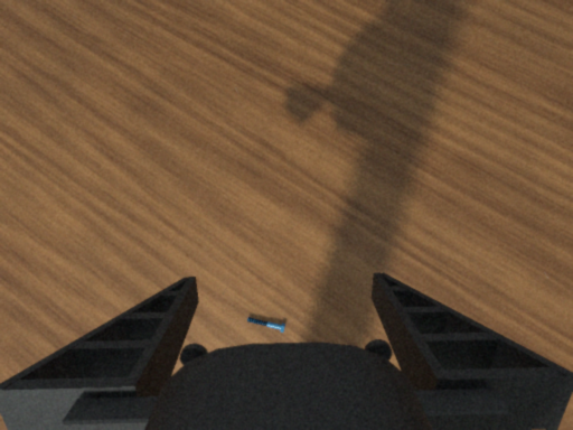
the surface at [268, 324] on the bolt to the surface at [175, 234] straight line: 11.3 cm
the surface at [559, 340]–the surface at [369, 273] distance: 15 cm
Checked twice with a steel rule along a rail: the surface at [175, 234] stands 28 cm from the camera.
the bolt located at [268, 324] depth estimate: 25.4 cm
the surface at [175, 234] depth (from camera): 28 cm
